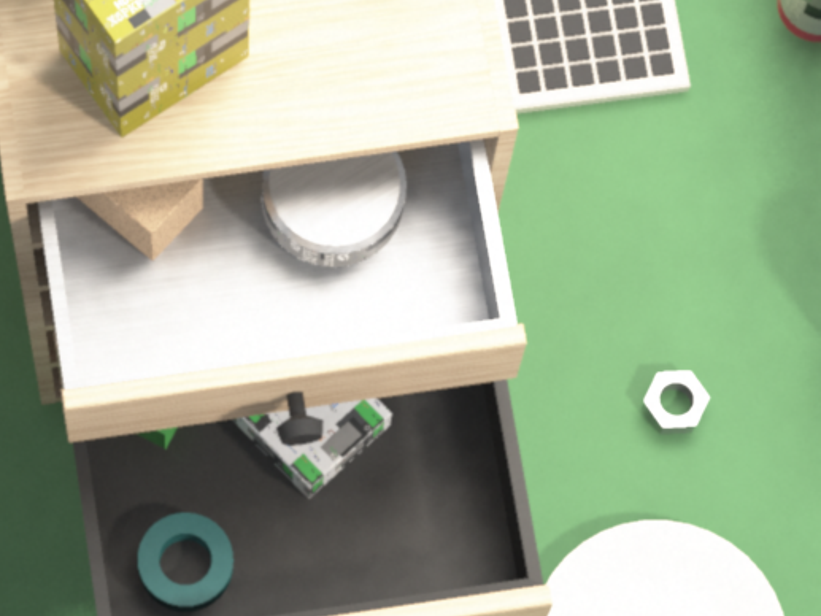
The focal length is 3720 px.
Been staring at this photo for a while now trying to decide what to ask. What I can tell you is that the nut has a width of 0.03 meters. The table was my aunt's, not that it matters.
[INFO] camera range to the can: 1.74 meters
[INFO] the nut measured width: 0.03 meters
